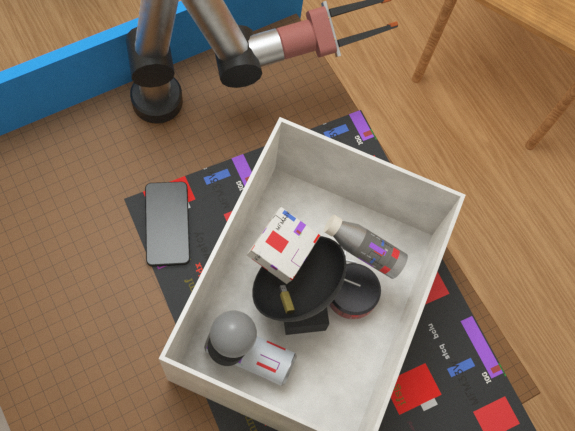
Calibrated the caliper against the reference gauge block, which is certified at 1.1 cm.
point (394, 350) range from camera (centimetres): 113.1
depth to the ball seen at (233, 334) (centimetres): 105.1
